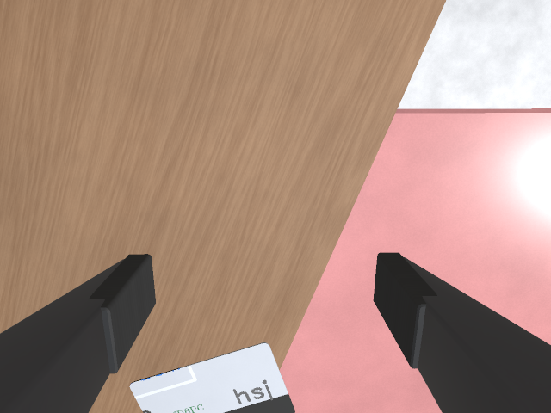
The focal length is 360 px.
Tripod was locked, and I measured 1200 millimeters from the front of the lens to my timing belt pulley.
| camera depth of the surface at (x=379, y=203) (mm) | 182 |
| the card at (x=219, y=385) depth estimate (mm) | 208 |
